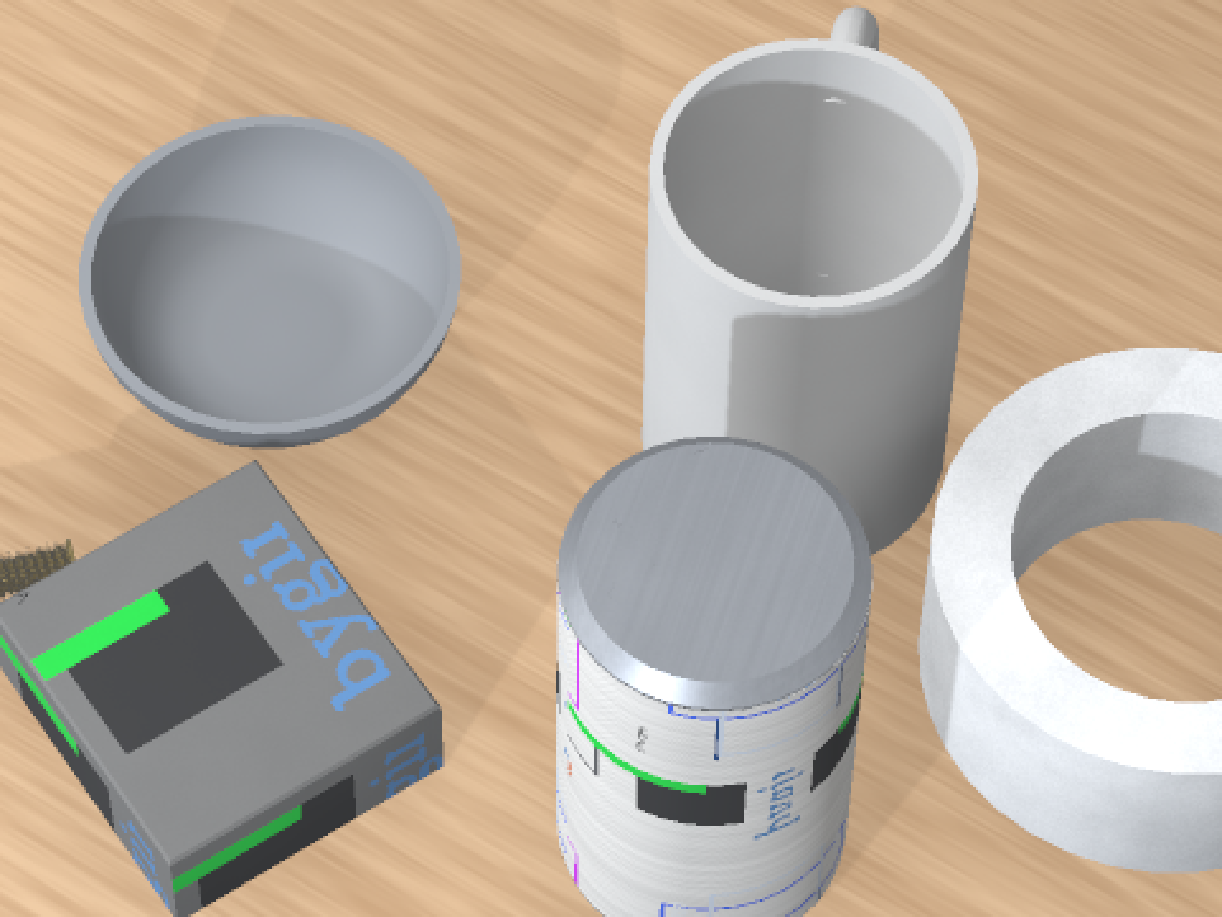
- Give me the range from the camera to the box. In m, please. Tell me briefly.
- About 1.122m from the camera.
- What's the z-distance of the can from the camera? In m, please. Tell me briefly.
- The can sits about 1.018m away.
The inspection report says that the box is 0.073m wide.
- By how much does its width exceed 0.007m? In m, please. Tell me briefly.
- That comes to 0.066m.
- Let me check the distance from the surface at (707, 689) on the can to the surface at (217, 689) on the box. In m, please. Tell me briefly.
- Straight line: 0.145m.
